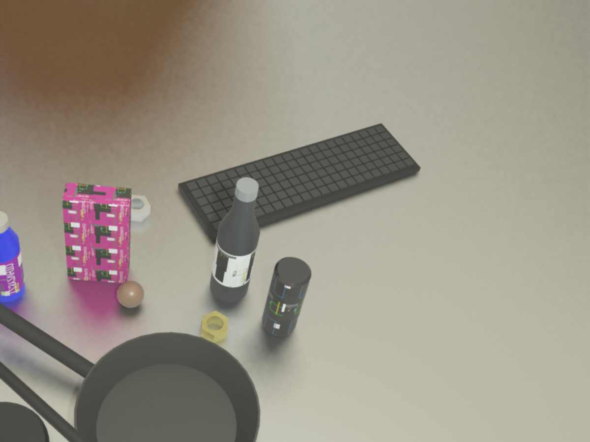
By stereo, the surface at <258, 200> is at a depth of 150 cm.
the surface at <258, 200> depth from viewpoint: 150 cm
